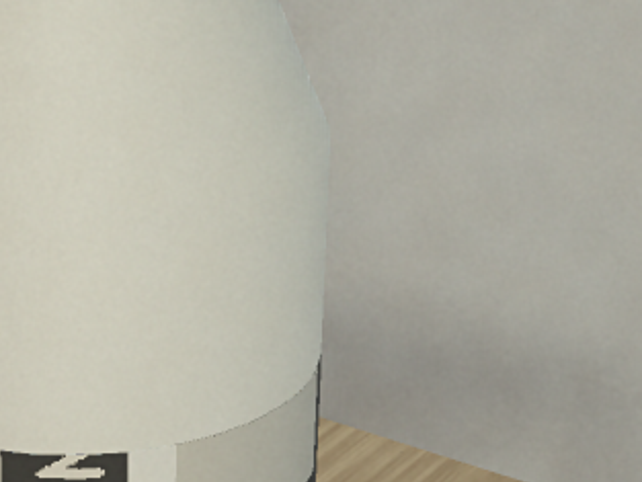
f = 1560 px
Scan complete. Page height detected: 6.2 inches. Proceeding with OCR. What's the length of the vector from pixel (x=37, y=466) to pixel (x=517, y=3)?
27.5 inches

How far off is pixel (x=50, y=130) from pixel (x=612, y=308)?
28.8 inches

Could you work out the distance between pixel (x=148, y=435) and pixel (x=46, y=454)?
0.6 inches

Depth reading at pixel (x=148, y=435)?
8.5 inches

